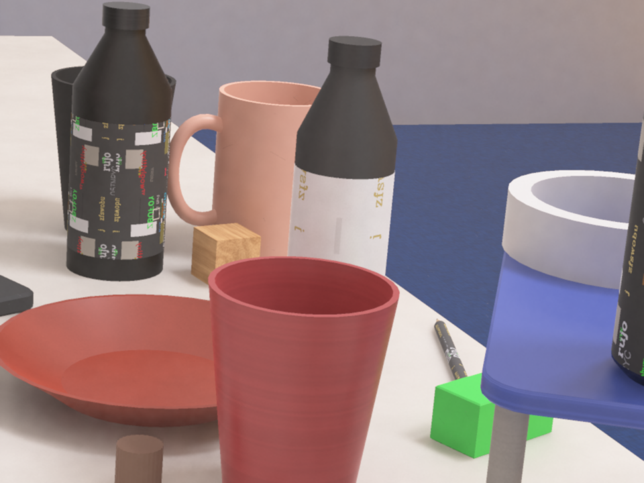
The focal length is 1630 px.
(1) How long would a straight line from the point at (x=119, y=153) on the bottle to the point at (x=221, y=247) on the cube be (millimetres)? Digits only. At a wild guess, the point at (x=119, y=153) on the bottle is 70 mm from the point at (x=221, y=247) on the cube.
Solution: 89
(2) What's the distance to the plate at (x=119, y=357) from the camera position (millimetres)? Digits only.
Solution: 907
